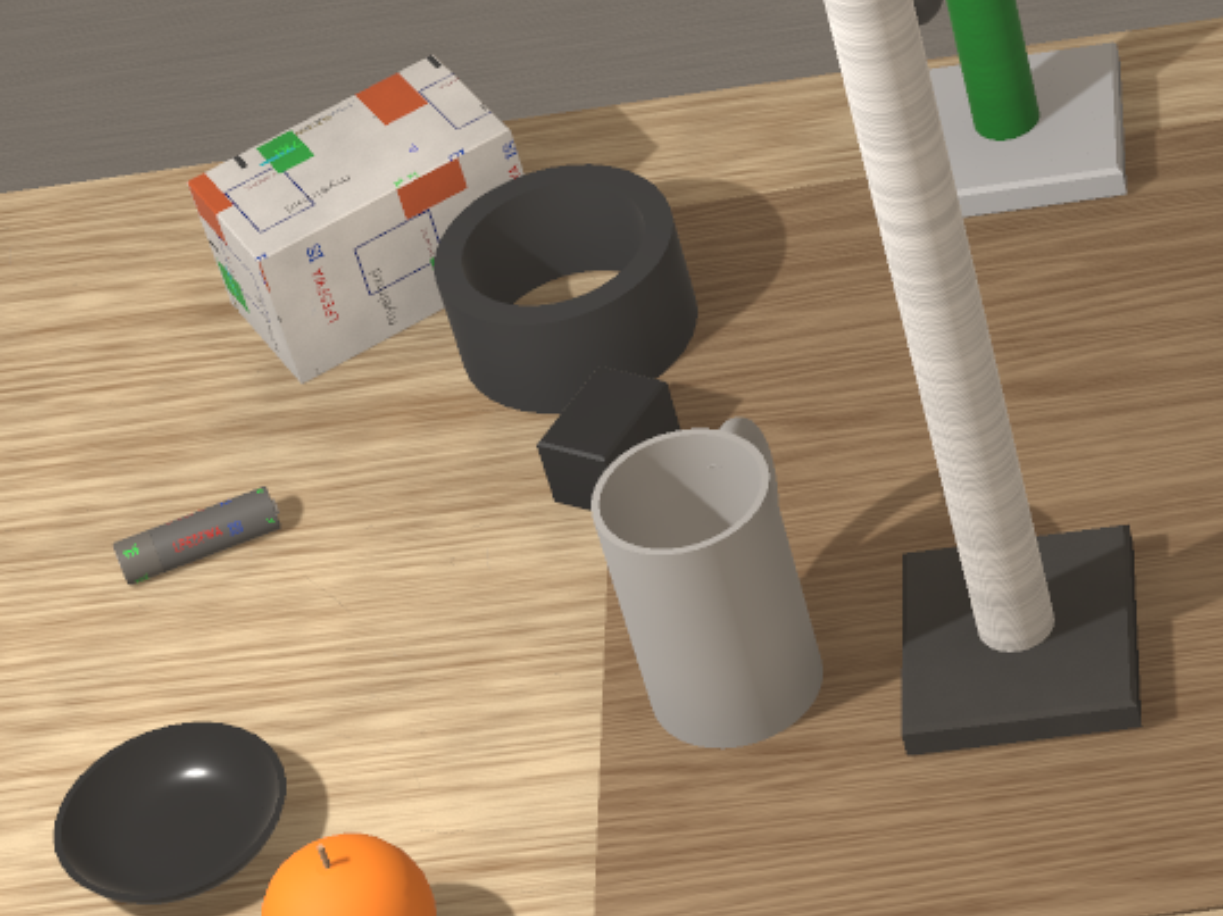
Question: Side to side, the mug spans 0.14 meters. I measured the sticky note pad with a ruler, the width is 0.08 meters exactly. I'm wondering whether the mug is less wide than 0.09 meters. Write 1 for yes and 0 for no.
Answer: 0

